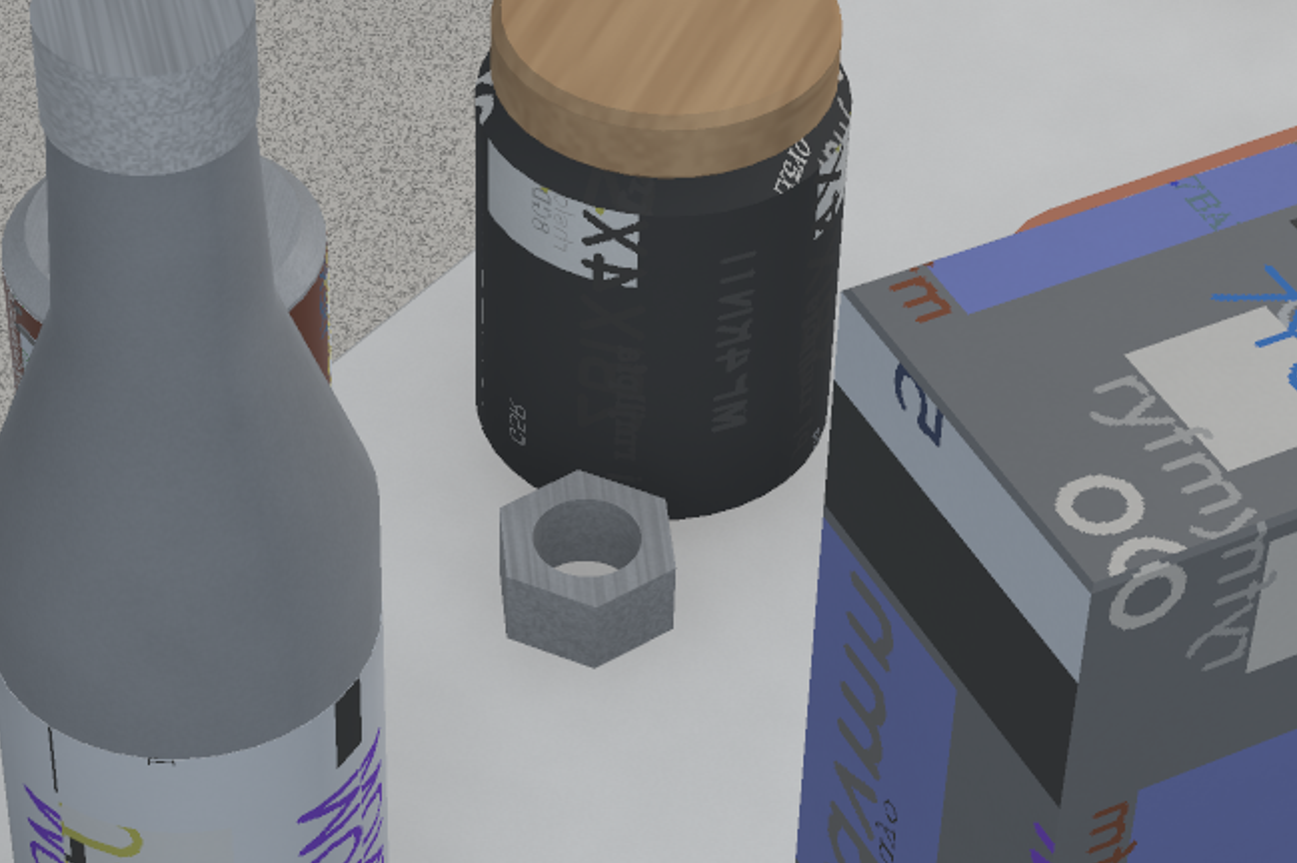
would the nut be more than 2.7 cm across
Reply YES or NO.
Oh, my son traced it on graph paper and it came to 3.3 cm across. YES
